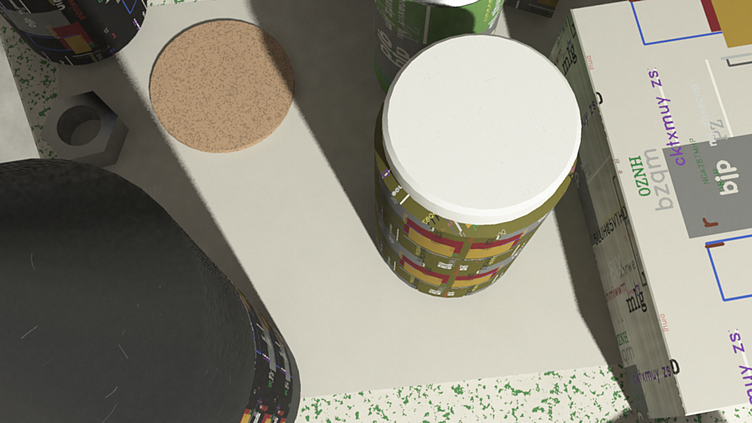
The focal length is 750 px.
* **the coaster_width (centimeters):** 8.5
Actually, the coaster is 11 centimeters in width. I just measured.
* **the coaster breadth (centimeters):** 11
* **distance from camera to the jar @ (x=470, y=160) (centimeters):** 35.8
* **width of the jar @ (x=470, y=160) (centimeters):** 9.9
